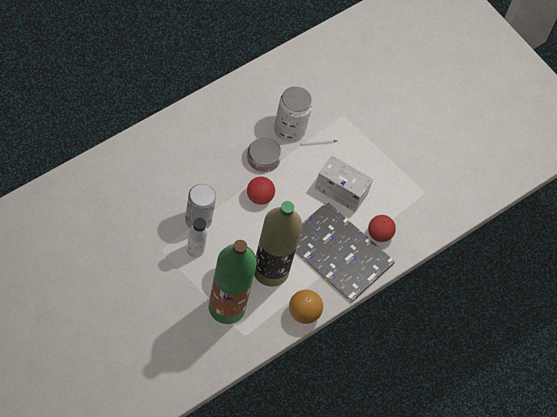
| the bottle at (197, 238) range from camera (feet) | 11.7 |
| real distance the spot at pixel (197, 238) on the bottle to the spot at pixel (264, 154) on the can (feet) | 1.1 |
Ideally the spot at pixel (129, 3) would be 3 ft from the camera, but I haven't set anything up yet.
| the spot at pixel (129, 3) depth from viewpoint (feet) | 16.2 |
